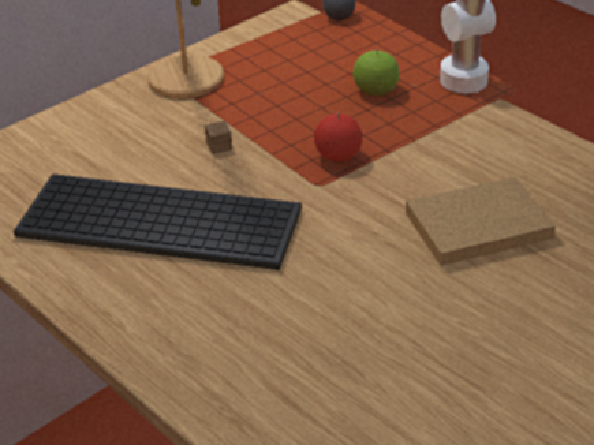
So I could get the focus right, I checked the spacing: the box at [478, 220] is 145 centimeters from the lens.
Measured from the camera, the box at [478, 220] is 145 centimeters away.
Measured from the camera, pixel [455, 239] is 142 centimeters away.
